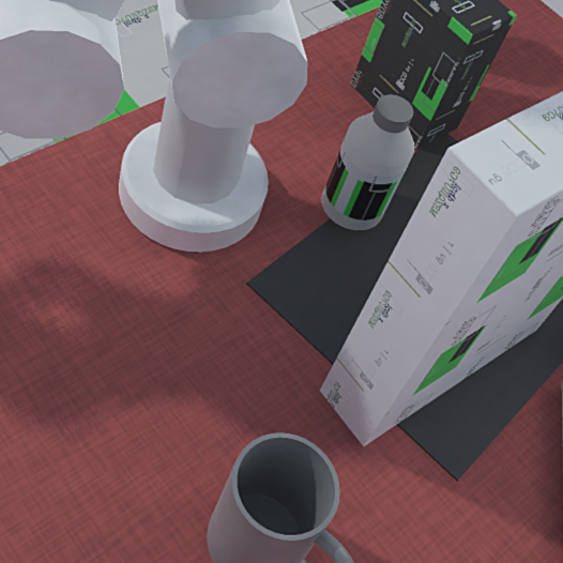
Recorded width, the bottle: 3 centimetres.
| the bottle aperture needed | 3 centimetres |
